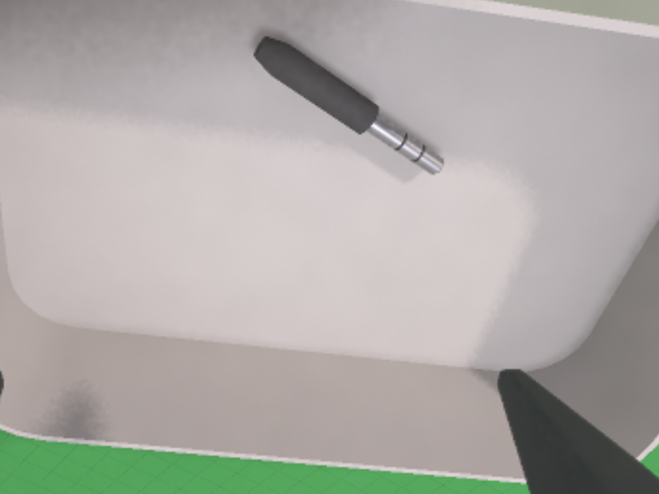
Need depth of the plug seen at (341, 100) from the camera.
about 20.6 cm
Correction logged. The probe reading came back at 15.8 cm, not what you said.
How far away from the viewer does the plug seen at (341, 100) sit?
15.8 cm
